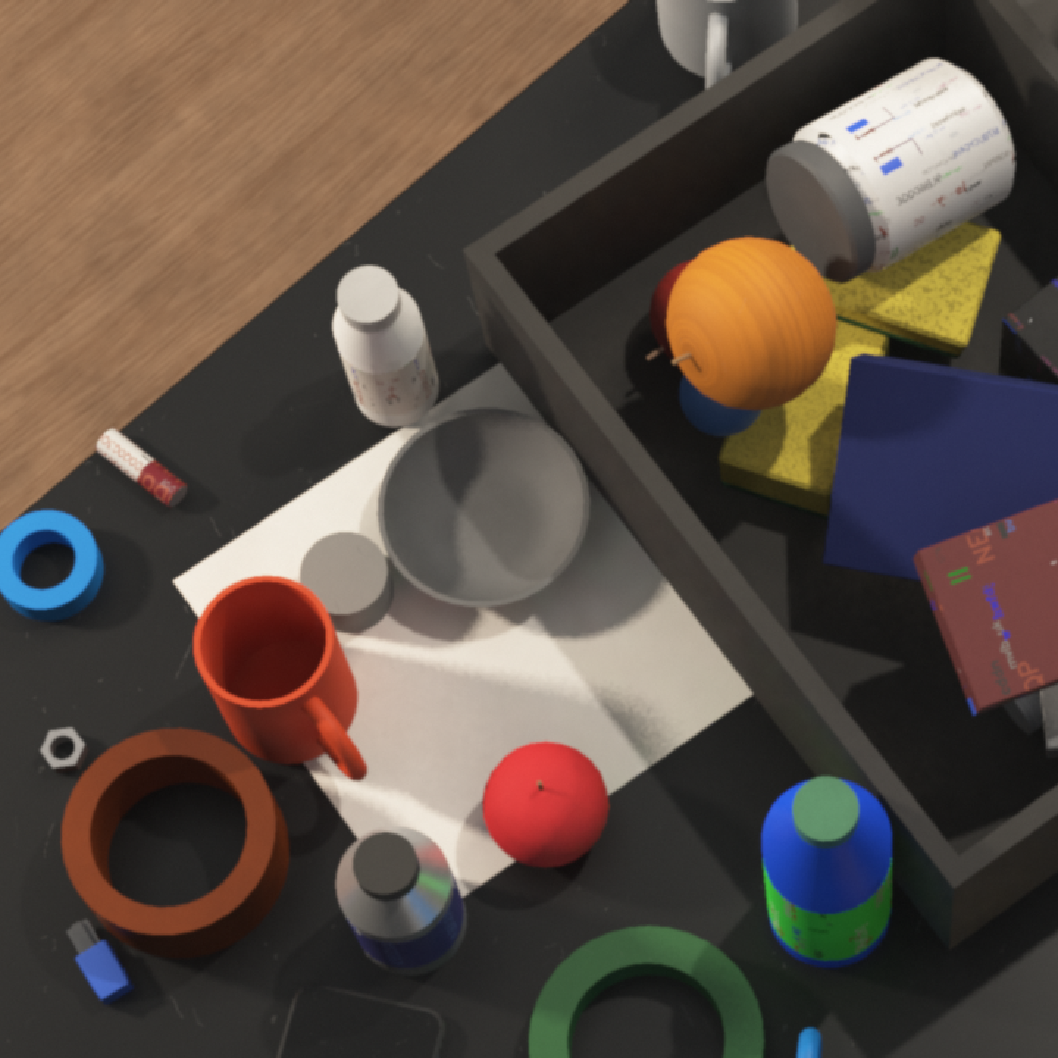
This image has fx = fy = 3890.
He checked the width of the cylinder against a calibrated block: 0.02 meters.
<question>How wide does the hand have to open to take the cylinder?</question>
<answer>0.02 meters wide.</answer>
